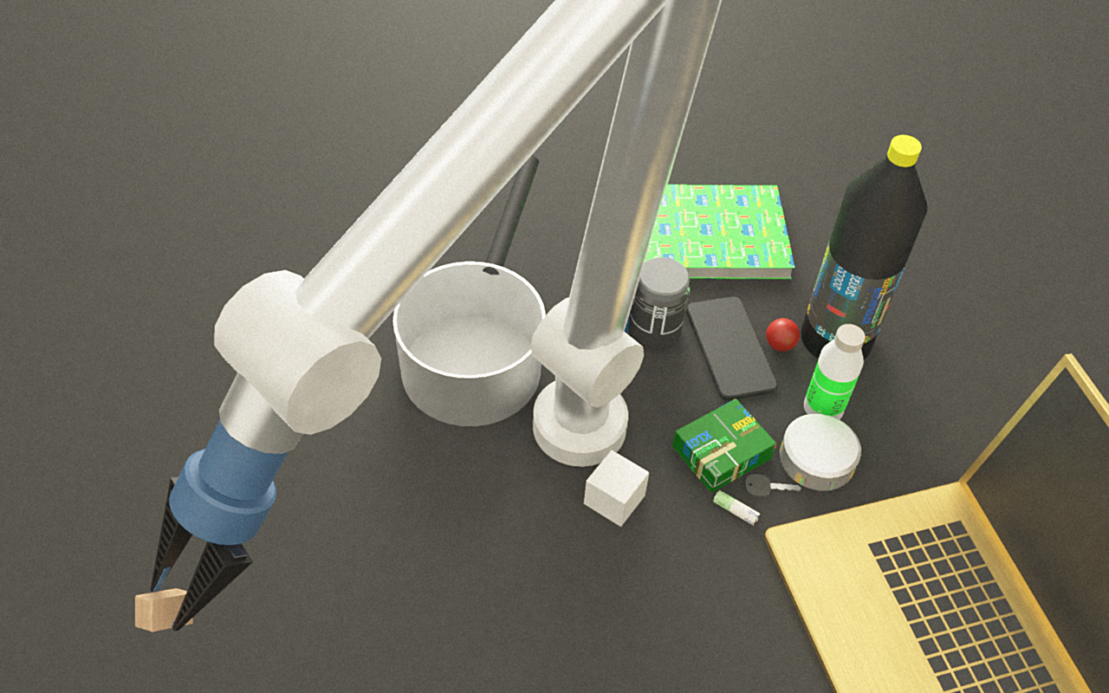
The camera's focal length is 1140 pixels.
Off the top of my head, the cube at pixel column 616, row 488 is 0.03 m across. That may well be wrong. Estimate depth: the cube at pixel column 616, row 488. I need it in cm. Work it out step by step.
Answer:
Actual span ≈ 5.7 cm
Edges: (593, 473), (638, 502)
Span in the image = √((638 − 593)² + (502 − 473)²) = 54 px
Depth = focal length × actual span ÷ span in the image = 1140 × 5.7 ÷ 54 = 120.3 cm
